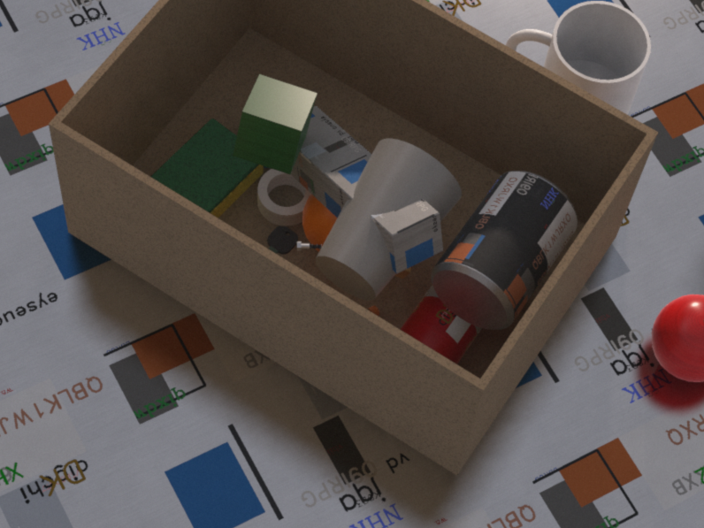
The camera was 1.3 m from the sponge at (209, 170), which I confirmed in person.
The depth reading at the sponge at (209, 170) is 1.3 m.
